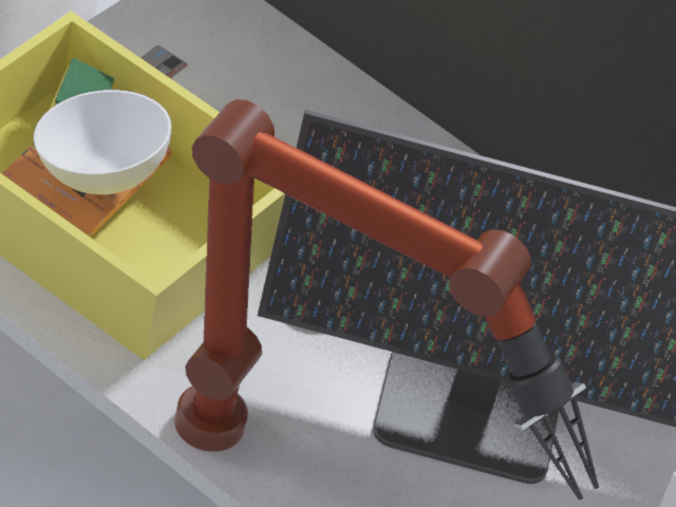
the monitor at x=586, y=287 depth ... 3.35 m.
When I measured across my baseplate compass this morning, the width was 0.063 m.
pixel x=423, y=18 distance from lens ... 3.81 m.
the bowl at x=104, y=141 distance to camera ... 3.65 m.
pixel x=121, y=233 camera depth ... 3.65 m.
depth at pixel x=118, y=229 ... 3.65 m.
